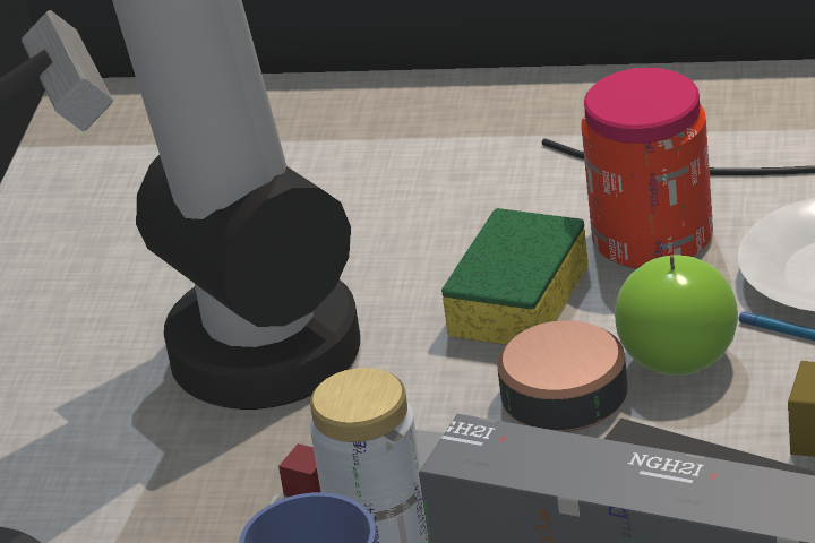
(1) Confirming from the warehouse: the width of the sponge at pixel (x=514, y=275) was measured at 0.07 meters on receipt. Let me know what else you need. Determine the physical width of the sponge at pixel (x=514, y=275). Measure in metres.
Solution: 0.07
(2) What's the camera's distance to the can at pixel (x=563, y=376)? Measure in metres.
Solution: 1.6
